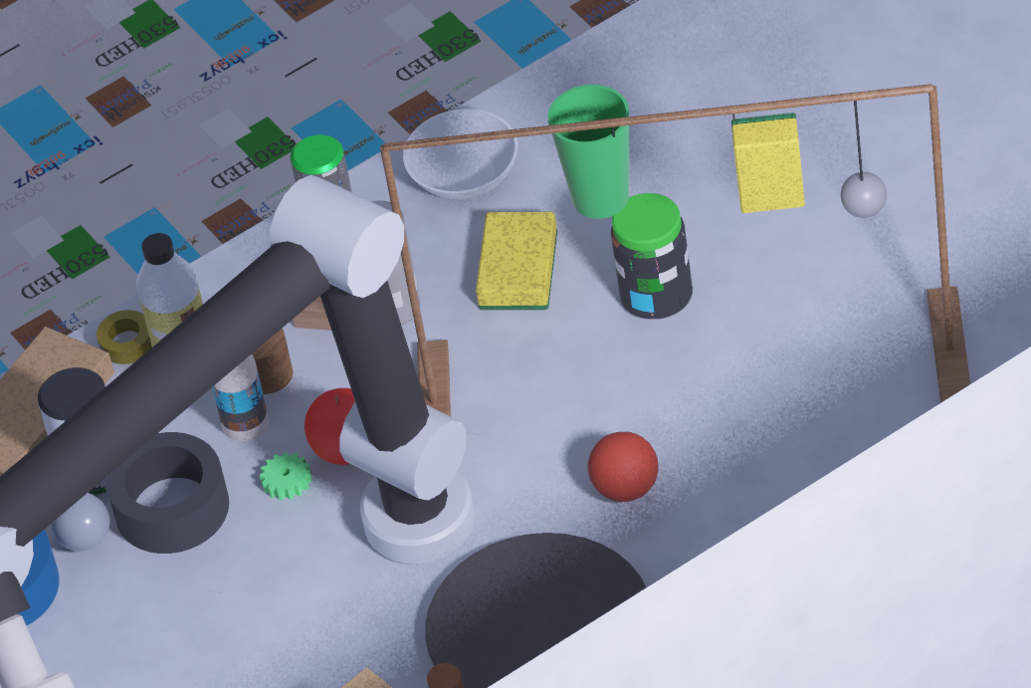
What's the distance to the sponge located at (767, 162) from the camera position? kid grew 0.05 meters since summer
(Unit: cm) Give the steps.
Real size ≈ 5.8 cm
Opposite edges: (735, 166), (800, 159)
Apparent size = √((800 - 735)² + (166 - 159)²) = 65 px
Focal length ≈ 4670 px
Distance from the camera = focal length · real size / apparent size = 4670 · 5.8 / 65 = 416.7 cm
